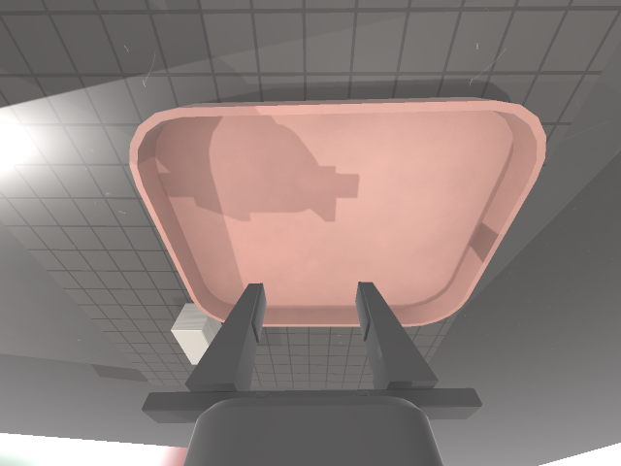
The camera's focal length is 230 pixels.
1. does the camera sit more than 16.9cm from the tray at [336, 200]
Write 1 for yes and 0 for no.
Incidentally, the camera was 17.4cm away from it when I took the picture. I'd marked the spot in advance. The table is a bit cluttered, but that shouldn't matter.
1
